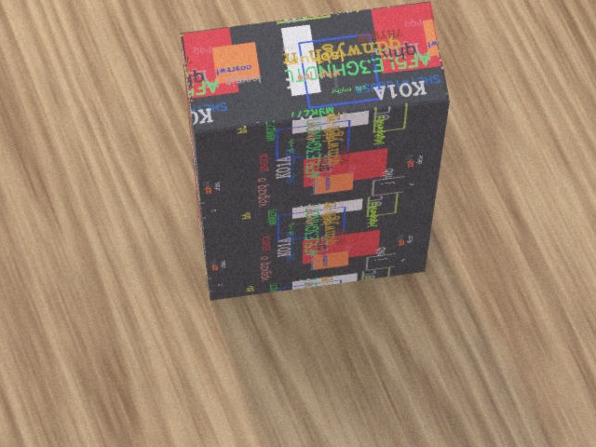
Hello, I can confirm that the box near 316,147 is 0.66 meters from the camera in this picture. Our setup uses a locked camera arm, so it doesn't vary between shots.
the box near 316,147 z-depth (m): 0.66
